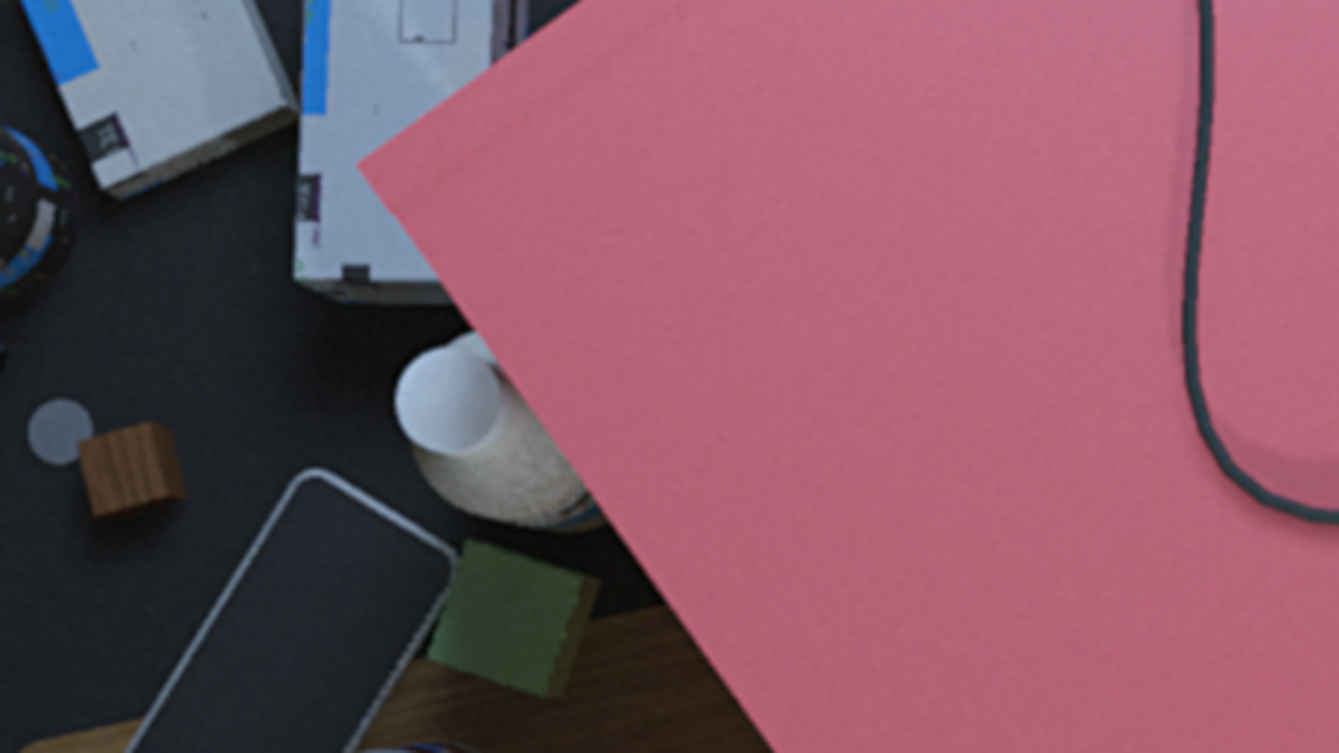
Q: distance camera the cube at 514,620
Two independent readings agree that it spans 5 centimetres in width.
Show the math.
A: Physical span = 5.0 cm (from the question)
Endpoints: (447, 597), (580, 641)
Span in the image = sqrt((580 - 447)^2 + (641 - 597)^2) = 140 px
Focal length: about 3340 px
Depth = focal length * physical span / span in the image = 3340 * 5.0 / 140 = 119.3 cm
